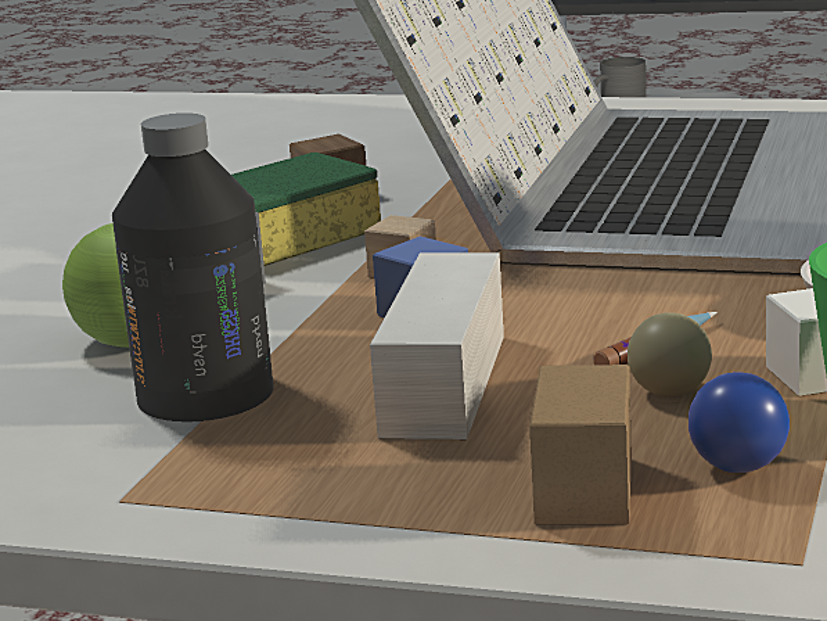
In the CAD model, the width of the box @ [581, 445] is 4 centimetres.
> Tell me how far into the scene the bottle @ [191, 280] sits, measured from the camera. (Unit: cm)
79.4 centimetres from the camera.
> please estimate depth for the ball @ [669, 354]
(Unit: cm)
79.2 centimetres from the camera.
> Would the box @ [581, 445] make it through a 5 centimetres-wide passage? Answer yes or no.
yes
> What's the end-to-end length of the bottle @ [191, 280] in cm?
It's 14.6 centimetres long.
